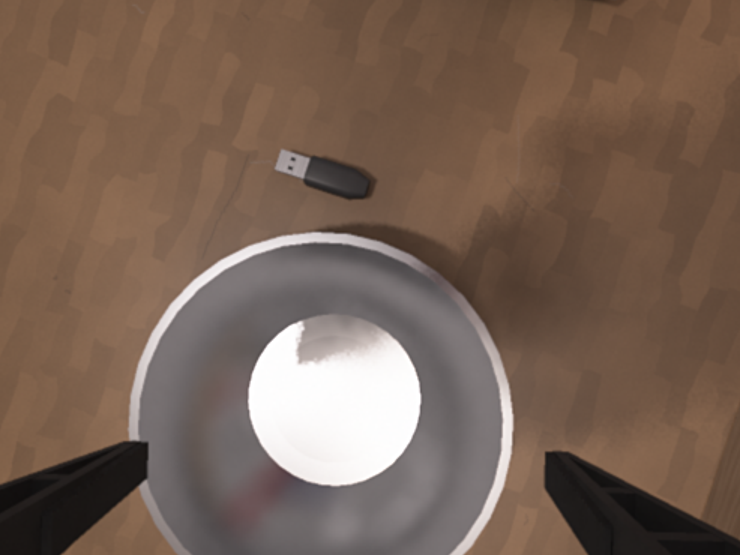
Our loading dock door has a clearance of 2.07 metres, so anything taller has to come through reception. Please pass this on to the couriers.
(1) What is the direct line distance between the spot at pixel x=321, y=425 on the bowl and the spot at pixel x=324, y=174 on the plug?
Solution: 0.1 metres
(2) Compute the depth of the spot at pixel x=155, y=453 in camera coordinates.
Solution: 0.18 metres
